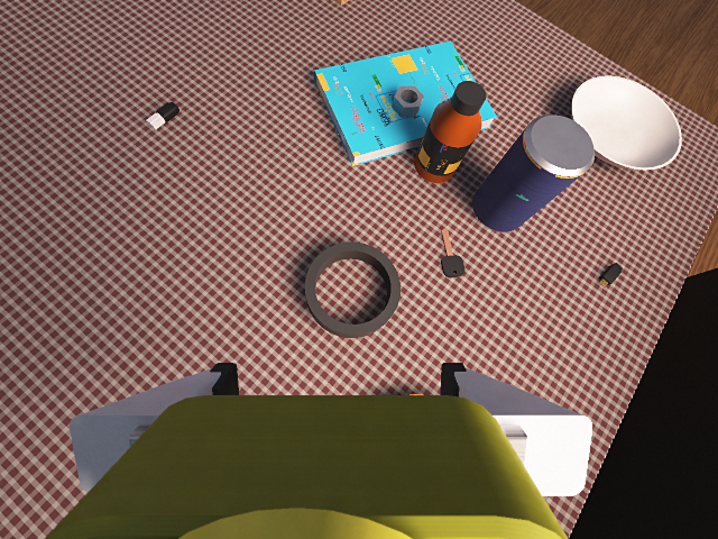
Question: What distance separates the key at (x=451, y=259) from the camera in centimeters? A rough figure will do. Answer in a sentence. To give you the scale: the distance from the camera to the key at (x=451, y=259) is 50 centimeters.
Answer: The key at (x=451, y=259) sits 50 centimeters from the camera.

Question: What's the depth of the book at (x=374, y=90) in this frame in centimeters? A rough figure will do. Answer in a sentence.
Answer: Relative to the camera, the book at (x=374, y=90) sits at a depth of 56 centimeters.

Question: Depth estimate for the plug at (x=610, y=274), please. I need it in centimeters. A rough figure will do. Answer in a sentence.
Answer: In camera coordinates, the plug at (x=610, y=274) has a depth of 51 centimeters.

